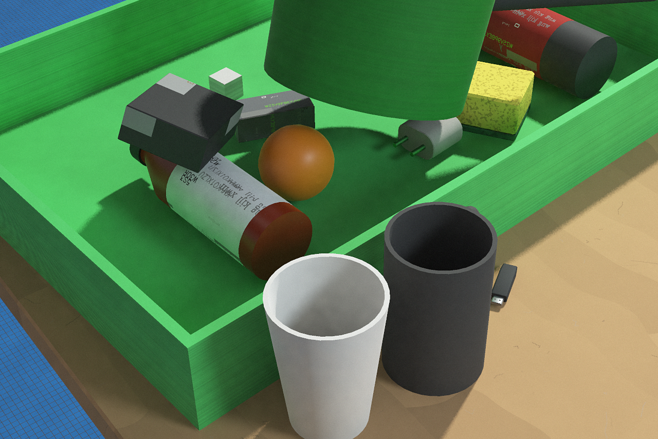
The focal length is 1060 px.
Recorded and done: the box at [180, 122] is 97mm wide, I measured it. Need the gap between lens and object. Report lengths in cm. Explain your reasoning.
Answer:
True span ≈ 9.7 cm, as given
Edges: (132, 101), (227, 141)
Span in the image = sqrt((227 - 132)^2 + (141 - 101)^2) = 103 px
Depth = focal length * true span / span in the image = 1060 * 9.7 / 103 = 99.8 cm
